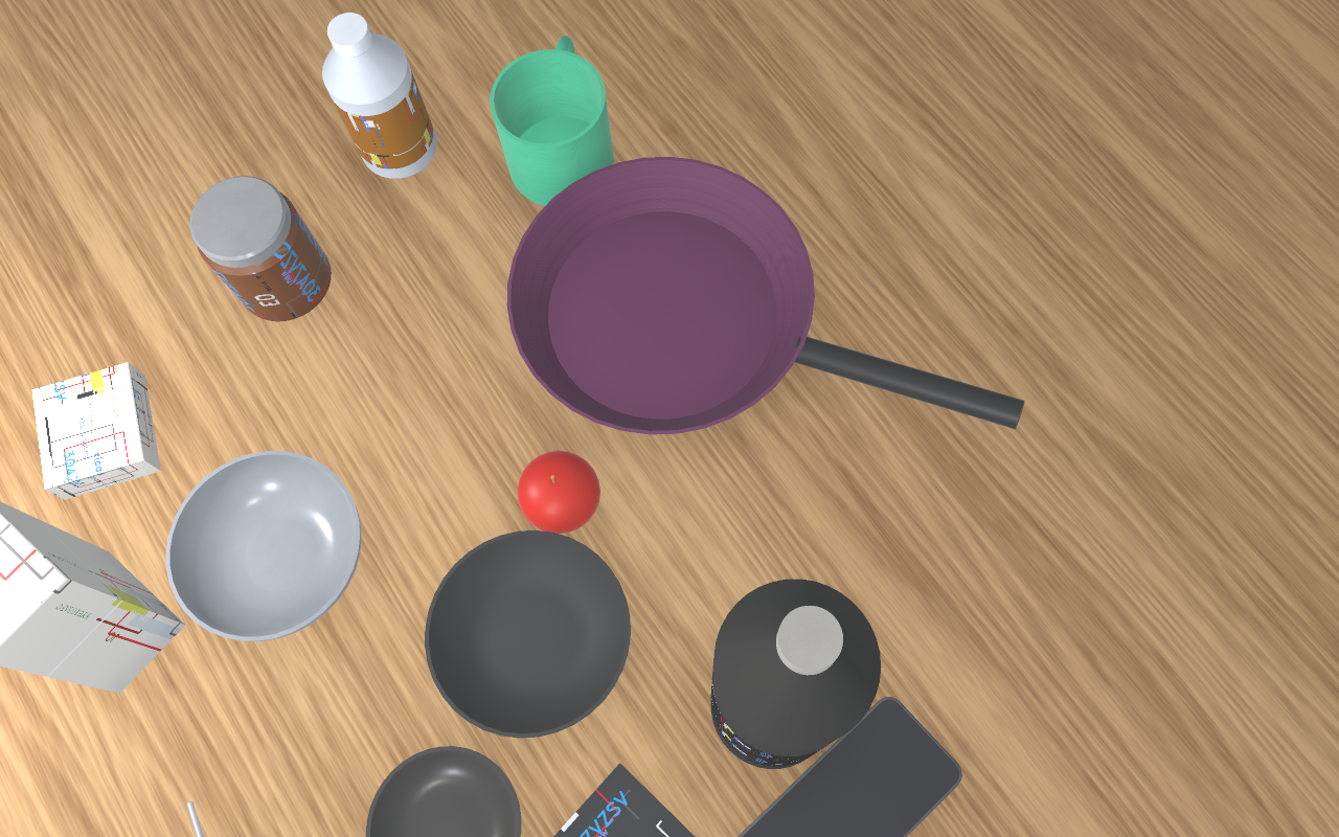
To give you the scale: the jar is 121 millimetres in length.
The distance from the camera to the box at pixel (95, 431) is 870 millimetres.
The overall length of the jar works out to 121 millimetres.
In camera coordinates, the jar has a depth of 832 millimetres.
